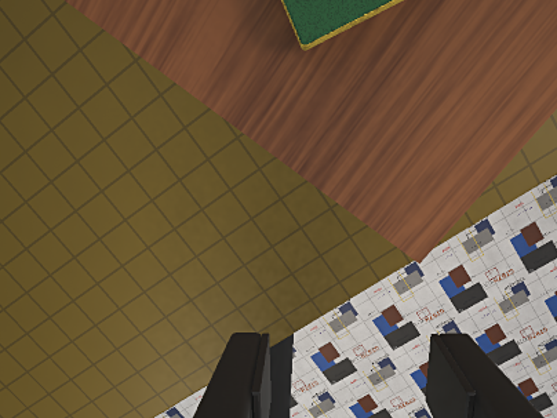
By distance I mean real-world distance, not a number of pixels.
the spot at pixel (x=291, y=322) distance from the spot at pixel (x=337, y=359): 0.857 metres
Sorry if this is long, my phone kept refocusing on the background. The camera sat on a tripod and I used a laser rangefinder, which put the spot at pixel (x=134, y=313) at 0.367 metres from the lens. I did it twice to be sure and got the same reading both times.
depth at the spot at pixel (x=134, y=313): 0.367 metres
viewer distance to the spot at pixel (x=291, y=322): 0.361 metres
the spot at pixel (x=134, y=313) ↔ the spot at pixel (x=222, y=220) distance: 0.114 metres
